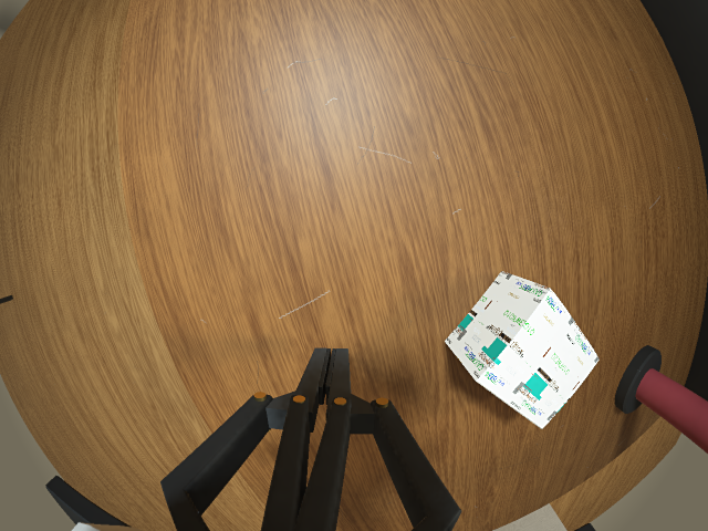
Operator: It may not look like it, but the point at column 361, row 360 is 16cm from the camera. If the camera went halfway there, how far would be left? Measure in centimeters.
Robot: That would be 8cm.
